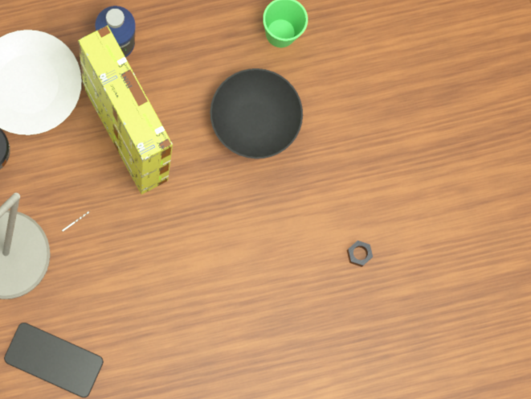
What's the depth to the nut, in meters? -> 2.66 meters
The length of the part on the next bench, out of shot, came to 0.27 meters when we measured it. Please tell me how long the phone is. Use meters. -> 0.16 meters
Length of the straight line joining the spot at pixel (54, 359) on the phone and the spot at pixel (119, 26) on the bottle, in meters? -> 0.57 meters
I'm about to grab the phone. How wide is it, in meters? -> 0.07 meters
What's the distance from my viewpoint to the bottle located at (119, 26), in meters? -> 2.62 meters
